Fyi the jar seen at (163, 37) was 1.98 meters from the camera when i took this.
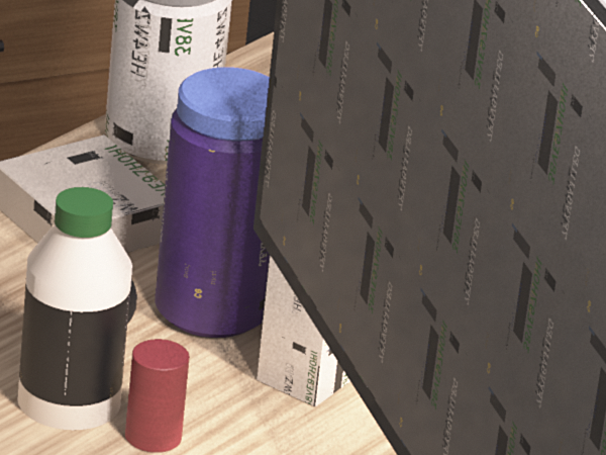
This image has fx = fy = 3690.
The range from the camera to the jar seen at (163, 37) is 1.98 meters.
